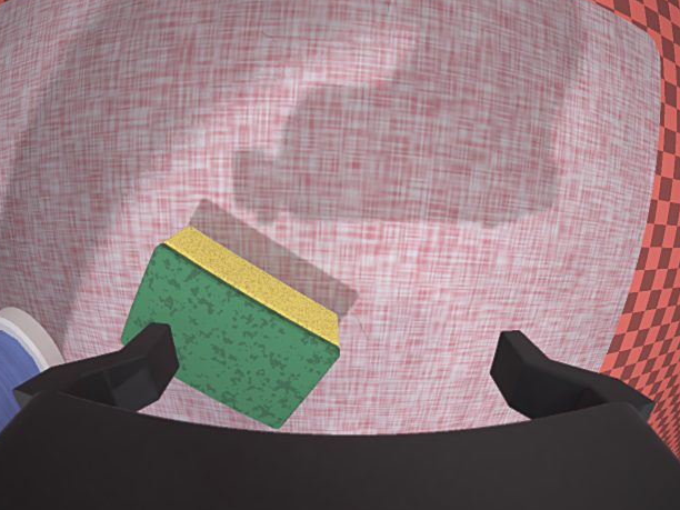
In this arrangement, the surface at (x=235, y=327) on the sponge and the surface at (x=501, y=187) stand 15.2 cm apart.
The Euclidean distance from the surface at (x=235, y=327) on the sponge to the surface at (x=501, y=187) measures 15.2 cm.
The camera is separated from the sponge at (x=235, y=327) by 14.7 cm.
